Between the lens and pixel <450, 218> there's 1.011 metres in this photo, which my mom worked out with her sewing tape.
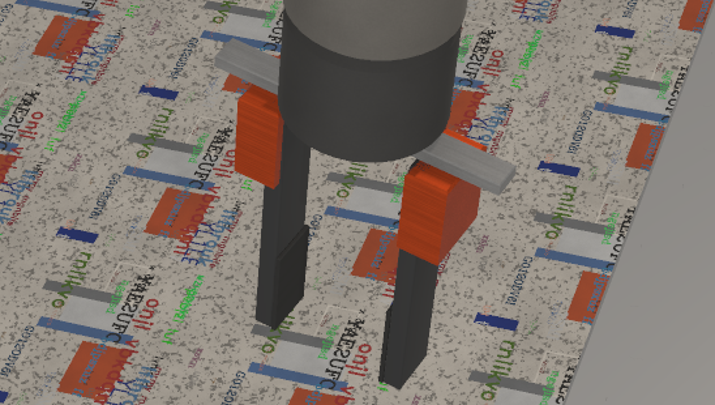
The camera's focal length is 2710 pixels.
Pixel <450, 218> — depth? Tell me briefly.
1.011 metres from the camera.
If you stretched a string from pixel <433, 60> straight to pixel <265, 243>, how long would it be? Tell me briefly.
It comes to 0.144 metres.
